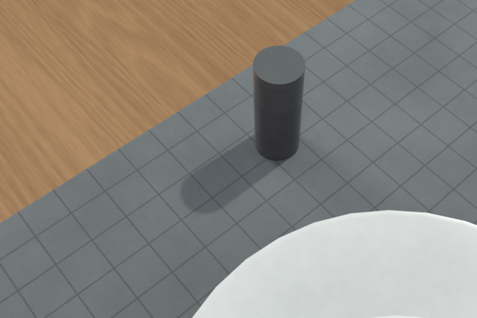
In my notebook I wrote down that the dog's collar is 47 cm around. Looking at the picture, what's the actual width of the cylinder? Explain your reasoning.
Depth ≈ 29.3 cm
Edge pixels: (253, 103), (302, 103)
Apparent size = 302 - 253 = 49 px
Focal length ≈ 610 px
Actual size = depth × apparent size / focal length = 29.3 × 49 / 610 = 2.4 cm
